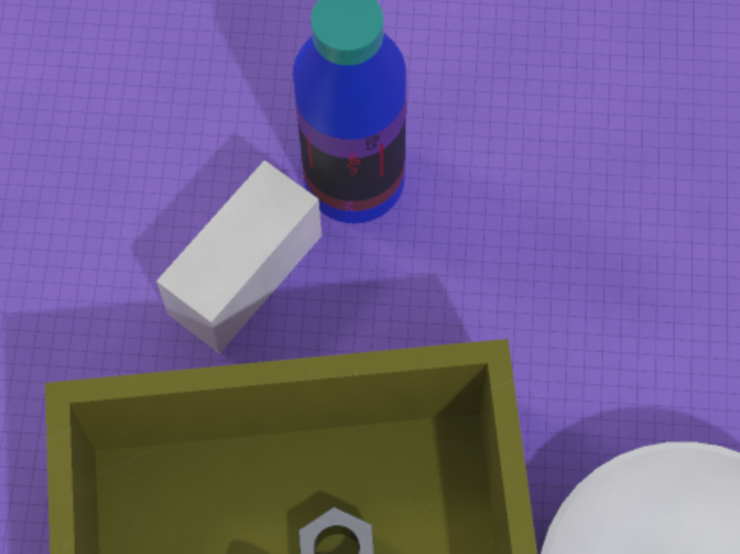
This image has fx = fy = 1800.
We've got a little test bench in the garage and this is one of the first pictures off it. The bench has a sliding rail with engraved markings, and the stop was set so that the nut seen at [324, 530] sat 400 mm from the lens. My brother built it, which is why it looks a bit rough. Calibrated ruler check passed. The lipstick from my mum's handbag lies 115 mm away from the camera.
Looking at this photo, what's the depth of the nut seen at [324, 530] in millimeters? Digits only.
400
